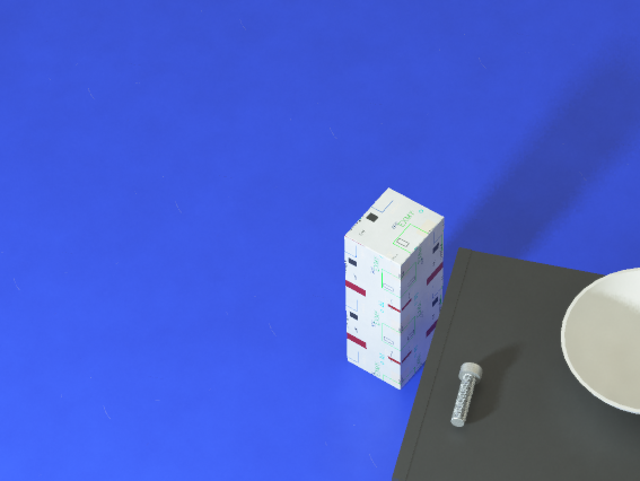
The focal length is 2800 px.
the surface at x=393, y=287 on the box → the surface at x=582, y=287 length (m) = 0.27
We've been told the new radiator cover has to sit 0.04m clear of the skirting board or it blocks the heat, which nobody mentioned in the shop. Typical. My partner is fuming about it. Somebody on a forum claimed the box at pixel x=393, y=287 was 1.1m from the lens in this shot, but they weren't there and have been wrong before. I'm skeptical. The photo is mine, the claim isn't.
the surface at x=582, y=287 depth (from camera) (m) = 2.41
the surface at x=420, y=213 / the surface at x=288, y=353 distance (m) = 0.24
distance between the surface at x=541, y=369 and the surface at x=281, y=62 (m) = 0.77
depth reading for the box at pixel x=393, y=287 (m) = 2.62
